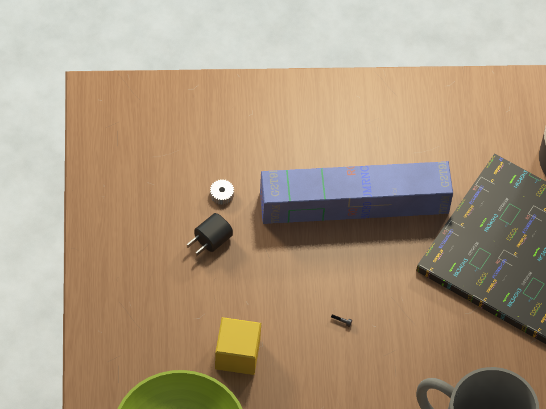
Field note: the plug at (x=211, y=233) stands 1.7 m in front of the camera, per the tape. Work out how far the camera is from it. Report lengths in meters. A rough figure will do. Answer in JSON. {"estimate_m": 1.7}
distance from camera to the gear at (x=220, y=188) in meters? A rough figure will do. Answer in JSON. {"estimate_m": 1.7}
